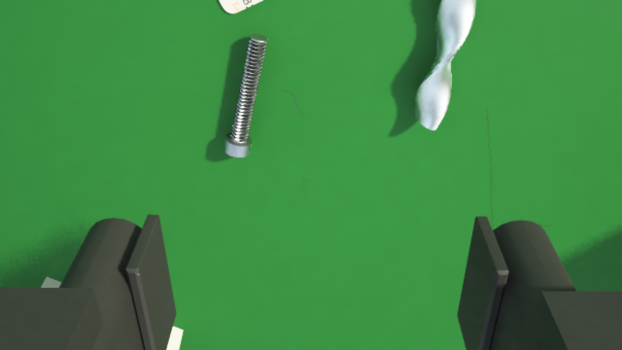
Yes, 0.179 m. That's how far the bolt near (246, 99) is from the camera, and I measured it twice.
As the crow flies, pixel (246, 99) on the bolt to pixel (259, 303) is 0.093 m.
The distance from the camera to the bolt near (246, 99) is 0.179 m.
